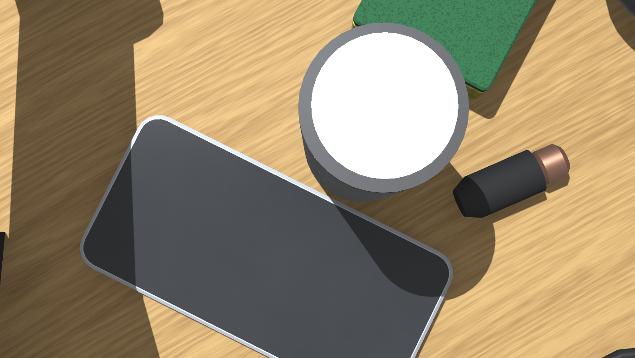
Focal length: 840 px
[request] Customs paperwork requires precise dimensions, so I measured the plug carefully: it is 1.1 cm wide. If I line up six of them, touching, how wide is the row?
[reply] Going by the figure you gave, it's 6.6 cm.
